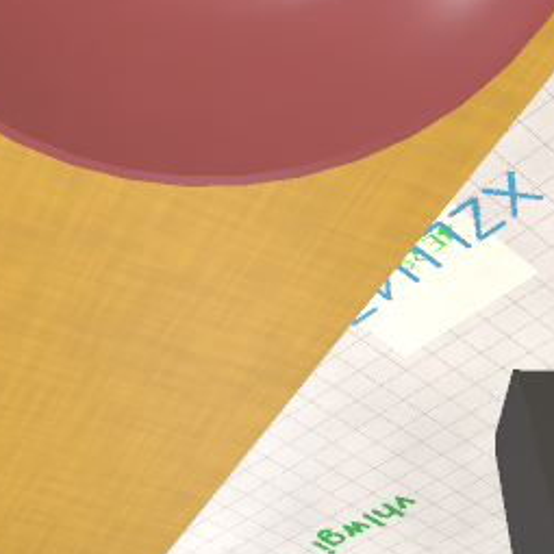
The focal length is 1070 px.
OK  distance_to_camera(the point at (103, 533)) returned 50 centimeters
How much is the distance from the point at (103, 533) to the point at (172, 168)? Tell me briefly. Straight line: 25.5 centimeters.
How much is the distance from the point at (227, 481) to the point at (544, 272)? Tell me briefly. 17.2 centimeters
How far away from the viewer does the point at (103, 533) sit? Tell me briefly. 50 centimeters from the camera.
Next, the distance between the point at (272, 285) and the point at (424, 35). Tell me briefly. 12.9 centimeters
